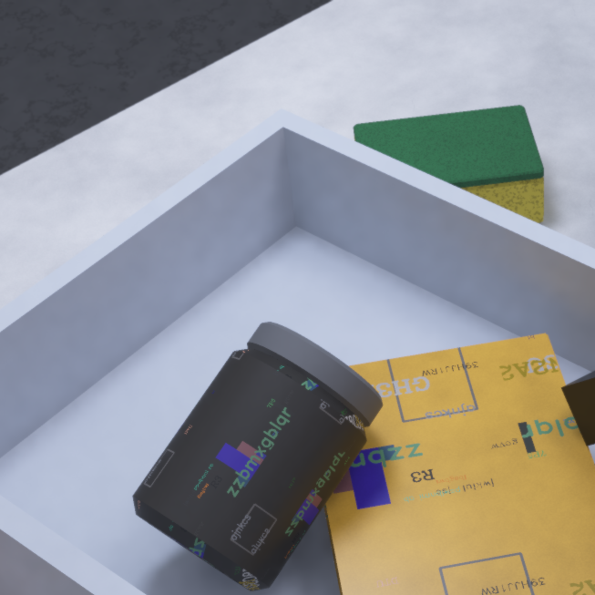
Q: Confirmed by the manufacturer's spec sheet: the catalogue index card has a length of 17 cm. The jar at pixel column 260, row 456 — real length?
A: 11 cm
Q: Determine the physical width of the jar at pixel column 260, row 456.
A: 7 cm
